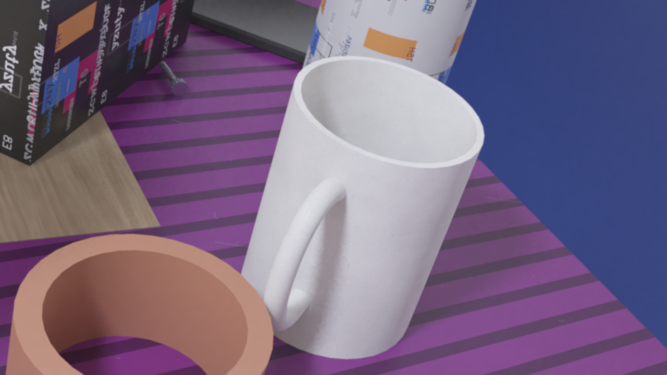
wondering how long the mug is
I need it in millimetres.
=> 134 millimetres
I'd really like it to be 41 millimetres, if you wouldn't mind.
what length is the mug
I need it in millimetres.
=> 134 millimetres
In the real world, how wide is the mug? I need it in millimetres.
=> 80 millimetres
